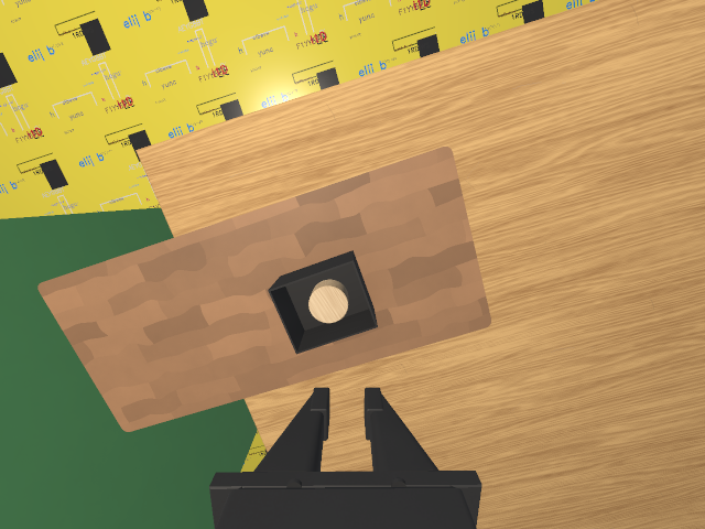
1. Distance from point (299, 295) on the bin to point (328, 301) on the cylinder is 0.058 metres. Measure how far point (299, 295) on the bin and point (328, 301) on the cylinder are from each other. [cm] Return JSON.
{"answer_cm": 5.8}
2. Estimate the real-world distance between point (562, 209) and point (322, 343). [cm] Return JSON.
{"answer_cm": 38.5}
